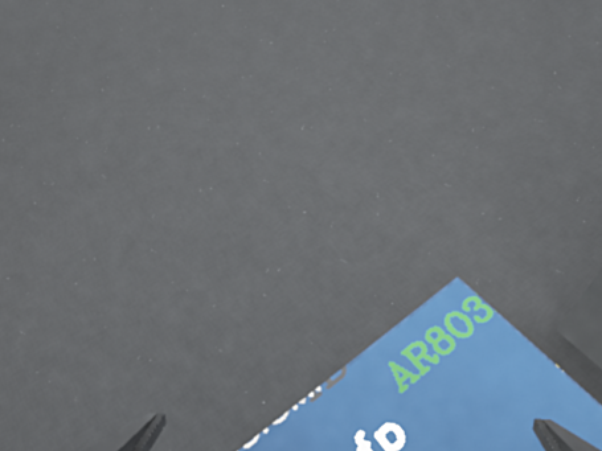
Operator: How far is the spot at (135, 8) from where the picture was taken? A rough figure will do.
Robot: Approx. 169 centimetres.
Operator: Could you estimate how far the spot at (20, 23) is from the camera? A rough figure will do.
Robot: Approx. 176 centimetres.
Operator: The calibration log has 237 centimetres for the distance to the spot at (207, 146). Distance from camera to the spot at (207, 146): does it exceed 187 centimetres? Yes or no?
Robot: Yes.
